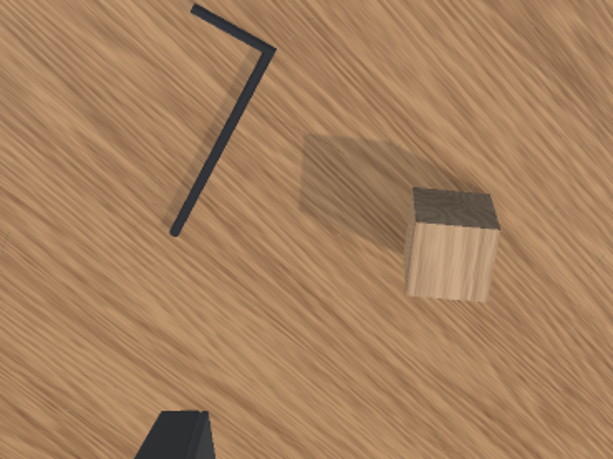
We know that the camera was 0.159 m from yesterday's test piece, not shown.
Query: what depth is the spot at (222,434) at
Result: 0.336 m.
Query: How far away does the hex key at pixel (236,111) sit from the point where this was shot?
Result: 0.269 m.
